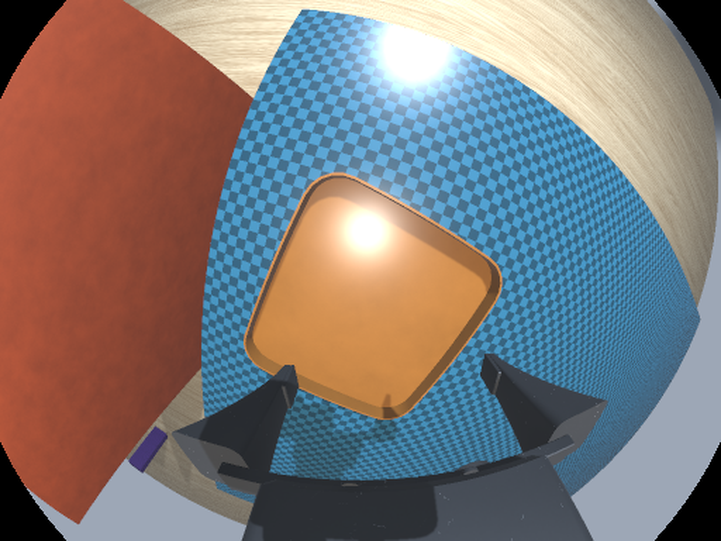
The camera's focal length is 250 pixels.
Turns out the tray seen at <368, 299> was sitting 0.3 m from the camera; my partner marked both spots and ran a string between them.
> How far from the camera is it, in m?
0.3 m
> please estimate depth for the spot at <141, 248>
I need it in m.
0.473 m
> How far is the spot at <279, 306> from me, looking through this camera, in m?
0.306 m
